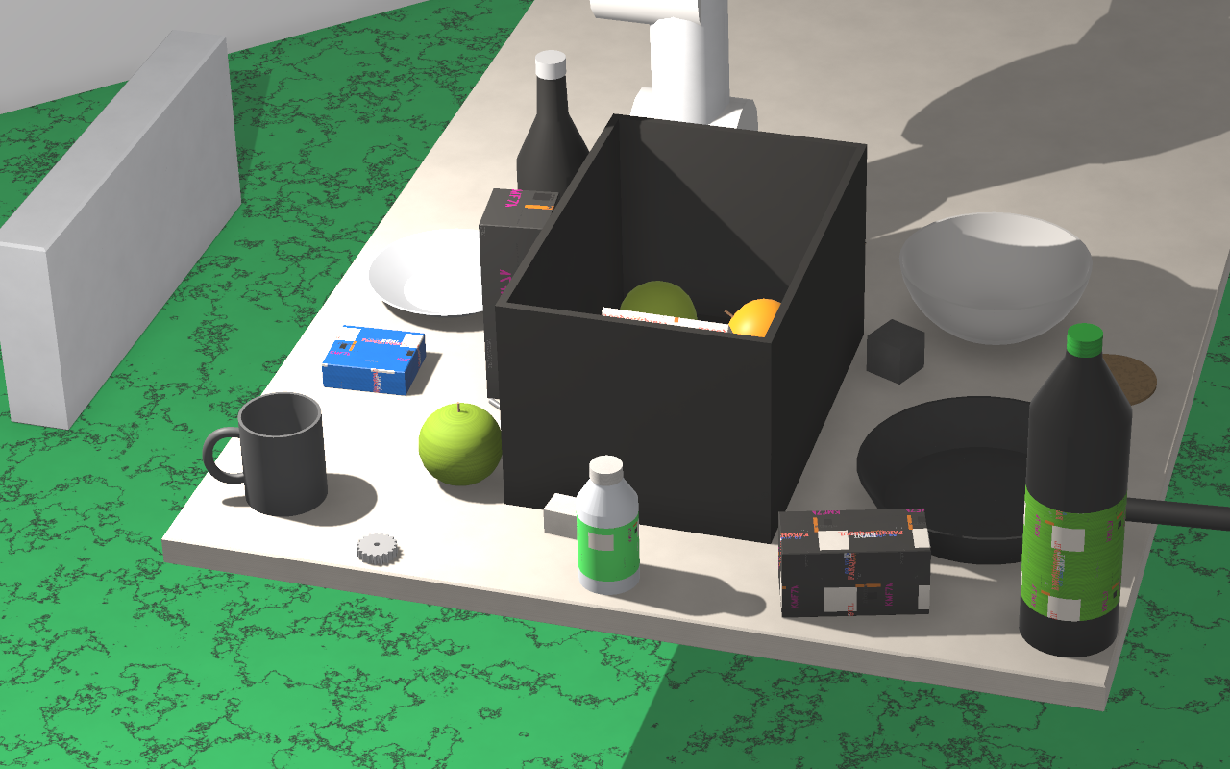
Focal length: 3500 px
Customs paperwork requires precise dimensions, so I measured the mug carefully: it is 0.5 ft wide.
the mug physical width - 0.5 ft
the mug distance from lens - 14 ft
